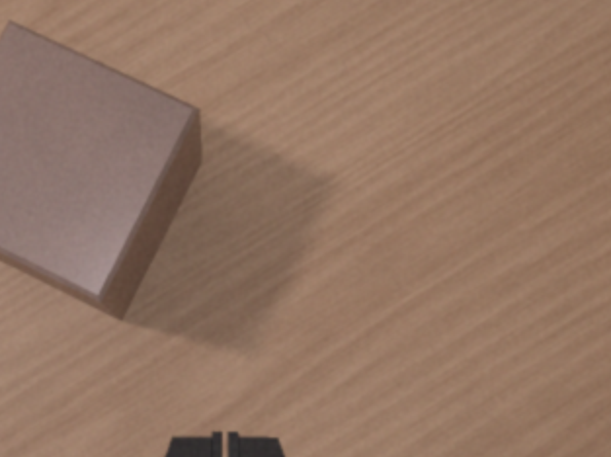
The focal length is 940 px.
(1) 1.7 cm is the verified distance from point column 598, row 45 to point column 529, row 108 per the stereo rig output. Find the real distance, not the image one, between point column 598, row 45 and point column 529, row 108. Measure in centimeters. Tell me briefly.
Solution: Straight line: 1.7 cm.
